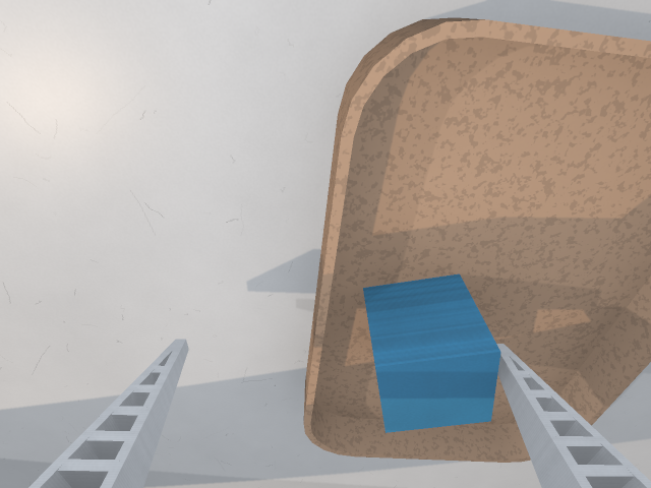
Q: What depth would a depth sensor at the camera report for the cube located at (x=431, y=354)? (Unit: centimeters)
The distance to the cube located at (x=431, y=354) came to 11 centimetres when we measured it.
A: It's 11 centimetres.
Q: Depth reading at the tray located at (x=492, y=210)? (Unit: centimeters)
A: That's 12.3 centimetres.
